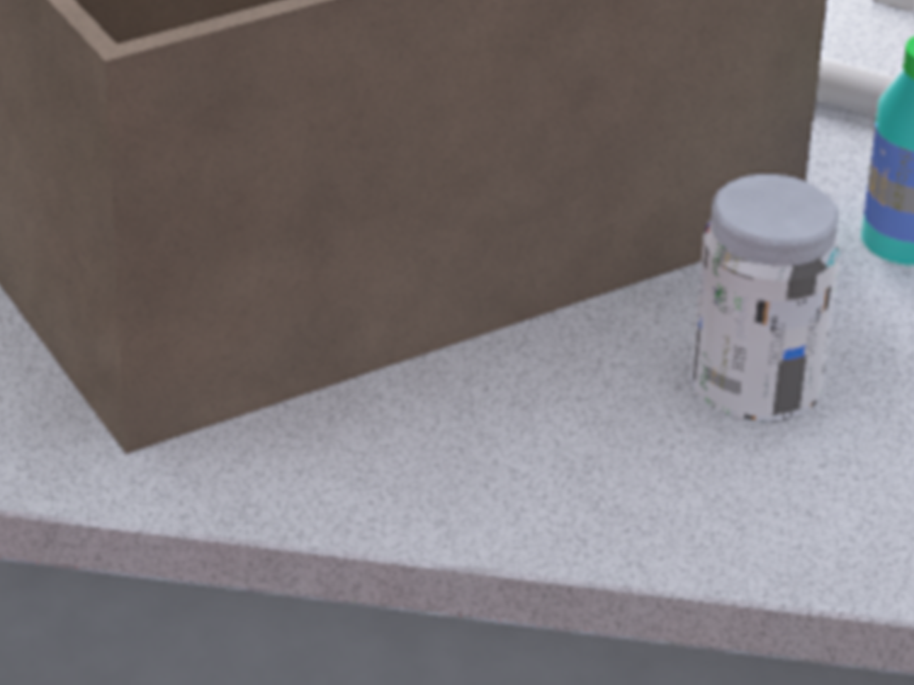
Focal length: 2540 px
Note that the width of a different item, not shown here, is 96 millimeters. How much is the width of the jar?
60 millimeters.
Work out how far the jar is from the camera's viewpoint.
1182 millimeters.
